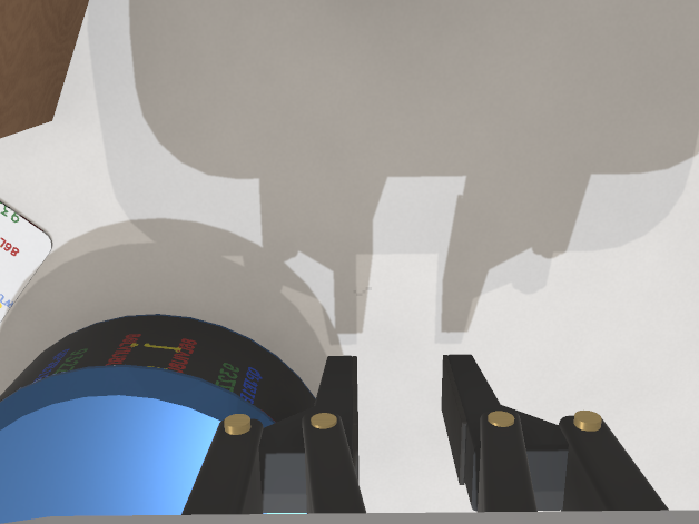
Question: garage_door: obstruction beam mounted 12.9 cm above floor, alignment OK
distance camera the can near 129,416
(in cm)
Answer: 14

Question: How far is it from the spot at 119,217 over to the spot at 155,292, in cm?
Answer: 1.9

